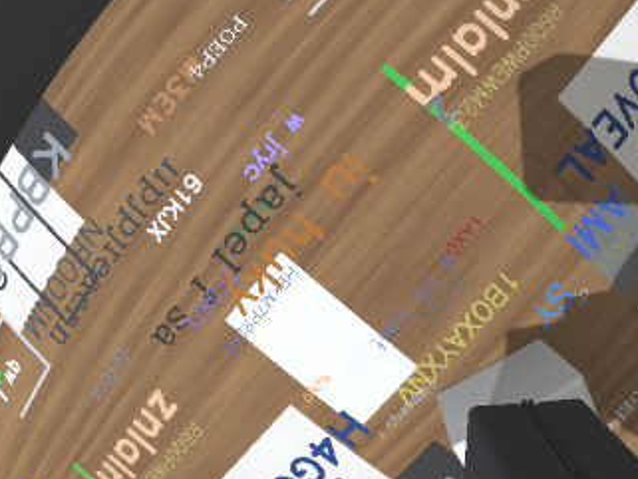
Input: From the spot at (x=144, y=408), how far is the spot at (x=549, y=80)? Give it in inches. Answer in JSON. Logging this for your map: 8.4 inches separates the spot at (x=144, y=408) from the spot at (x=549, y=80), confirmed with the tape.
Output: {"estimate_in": 8.4}
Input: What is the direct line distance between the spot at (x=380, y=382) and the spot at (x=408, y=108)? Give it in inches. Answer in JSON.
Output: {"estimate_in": 4.1}
